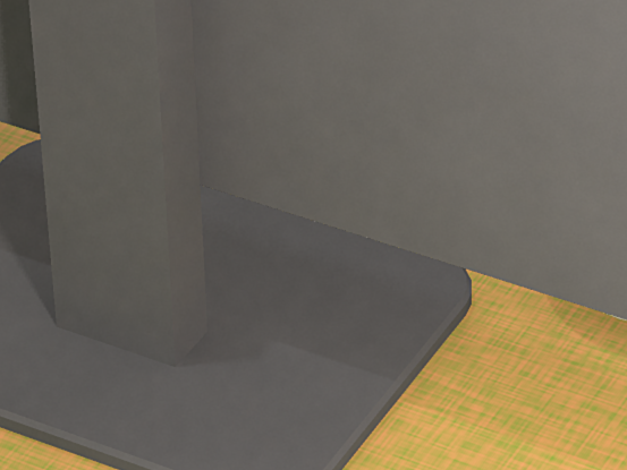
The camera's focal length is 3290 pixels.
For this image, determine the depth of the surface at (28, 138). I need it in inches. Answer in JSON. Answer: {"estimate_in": 56.4}
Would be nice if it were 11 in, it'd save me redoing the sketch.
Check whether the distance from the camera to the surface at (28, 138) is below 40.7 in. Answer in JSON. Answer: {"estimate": false}
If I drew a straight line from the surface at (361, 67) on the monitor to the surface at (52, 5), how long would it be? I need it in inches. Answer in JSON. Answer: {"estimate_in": 4.6}
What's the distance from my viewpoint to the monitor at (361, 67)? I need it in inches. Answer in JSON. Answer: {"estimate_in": 46.9}
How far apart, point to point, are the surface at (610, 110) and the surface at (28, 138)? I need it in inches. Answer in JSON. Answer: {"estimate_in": 14.4}
